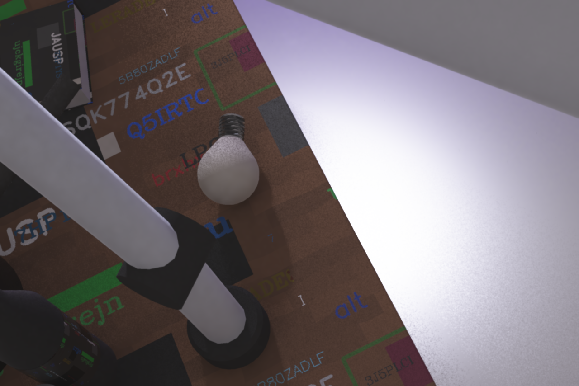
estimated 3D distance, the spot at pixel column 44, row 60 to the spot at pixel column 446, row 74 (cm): 116.4
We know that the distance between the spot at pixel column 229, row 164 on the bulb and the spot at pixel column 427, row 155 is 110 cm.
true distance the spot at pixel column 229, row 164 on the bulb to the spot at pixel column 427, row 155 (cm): 110
